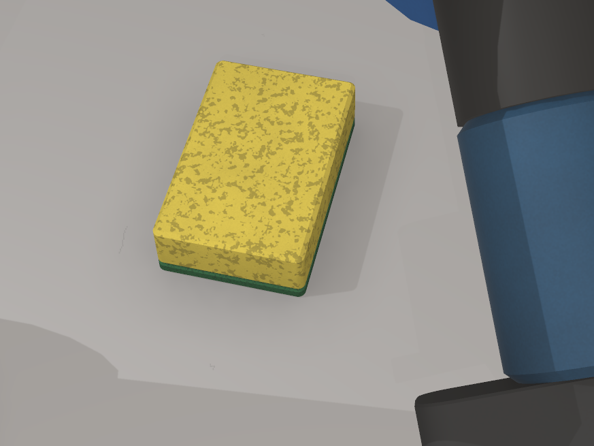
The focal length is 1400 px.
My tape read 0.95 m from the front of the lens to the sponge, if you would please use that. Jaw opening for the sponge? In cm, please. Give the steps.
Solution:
Distance from the camera ≈ 95.0 cm, as given
Endpoints: (182, 154), (333, 198)
Size in the image = √((333 - 182)² + (198 - 154)²) = 157 px
True size = distance from the camera · size in the image / focal length = 95.0 · 157 / 1400 = 10.7 cm
